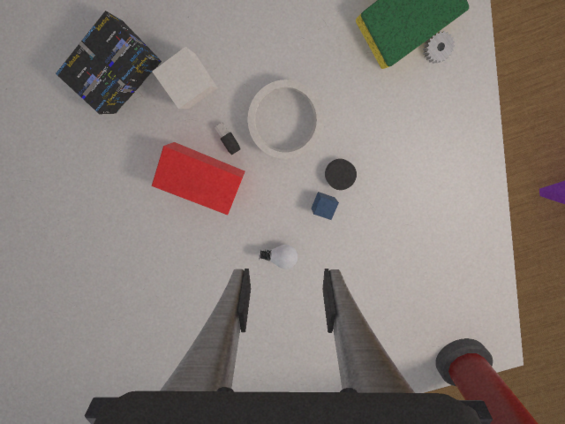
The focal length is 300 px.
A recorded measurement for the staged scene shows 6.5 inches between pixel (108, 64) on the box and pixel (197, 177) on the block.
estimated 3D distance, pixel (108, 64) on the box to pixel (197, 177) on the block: 6.5 inches
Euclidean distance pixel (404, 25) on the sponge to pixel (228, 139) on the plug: 10.3 inches
